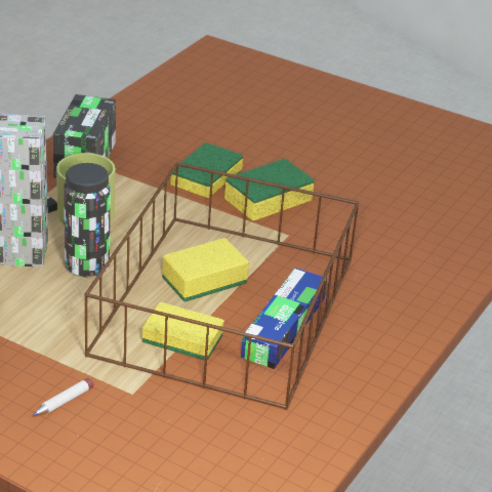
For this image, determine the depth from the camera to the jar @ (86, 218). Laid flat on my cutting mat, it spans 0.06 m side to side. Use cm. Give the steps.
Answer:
True size = 6.0 cm (your figure)
Edge pixels: (65, 219), (110, 219)
Apparent size = 110 − 65 = 45 px
Focal length ≈ 1300 px
Depth = focal length × true size / apparent size = 1300 × 6.0 / 45 = 173.3 cm
